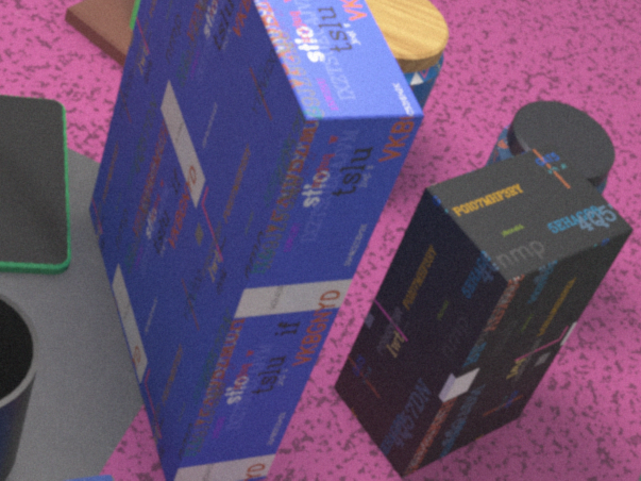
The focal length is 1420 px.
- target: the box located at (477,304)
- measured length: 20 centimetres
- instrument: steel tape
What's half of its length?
10 centimetres

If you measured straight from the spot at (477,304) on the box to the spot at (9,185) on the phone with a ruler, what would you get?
~31.7 centimetres

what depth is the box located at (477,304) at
~71.4 centimetres

